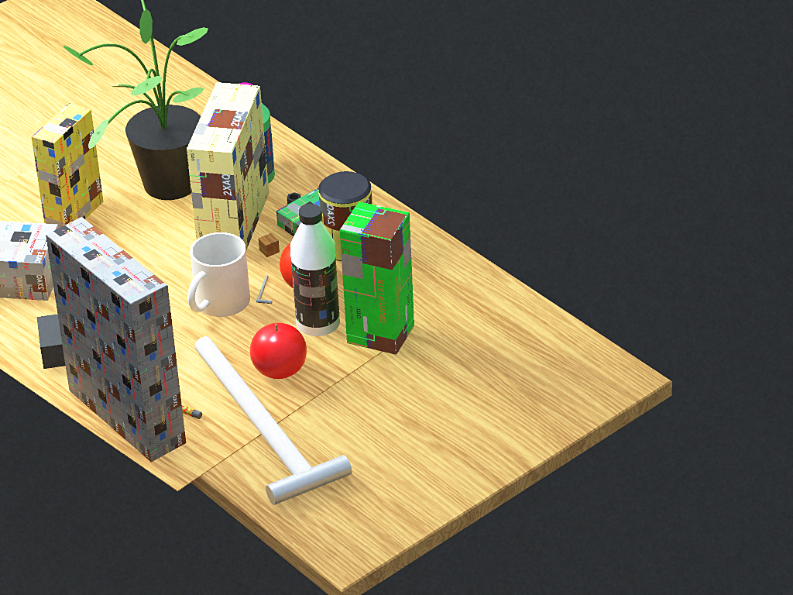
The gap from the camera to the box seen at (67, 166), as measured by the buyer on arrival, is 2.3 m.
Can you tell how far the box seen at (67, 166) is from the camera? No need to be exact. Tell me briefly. The range from the camera to the box seen at (67, 166) is 2.3 m.
